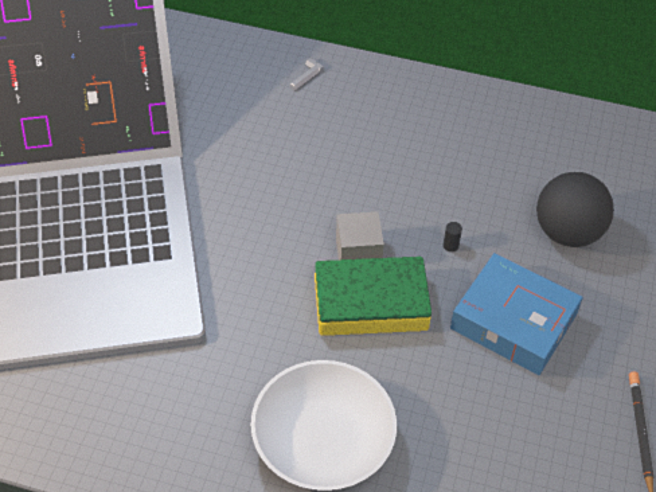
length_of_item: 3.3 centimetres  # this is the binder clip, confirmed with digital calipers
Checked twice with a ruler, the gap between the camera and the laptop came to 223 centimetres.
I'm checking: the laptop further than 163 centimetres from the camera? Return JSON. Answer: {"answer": true}
